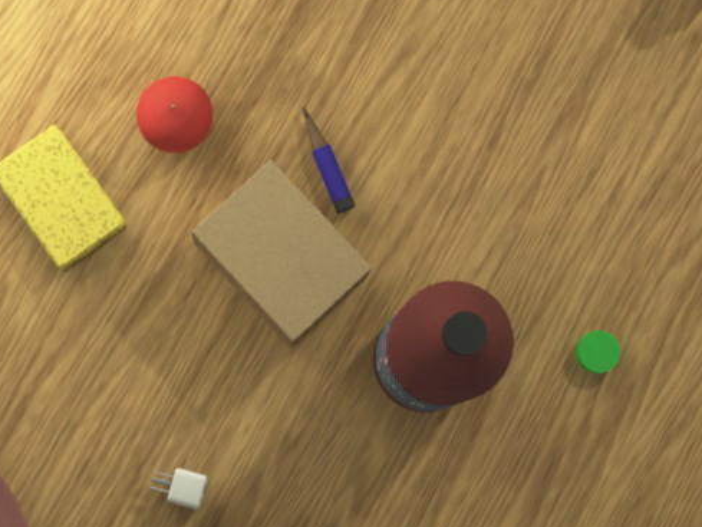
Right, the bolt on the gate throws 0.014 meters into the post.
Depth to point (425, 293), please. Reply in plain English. It's roughly 1.44 meters from the lens.
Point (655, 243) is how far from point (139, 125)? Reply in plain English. Roughly 0.45 meters in a straight line.
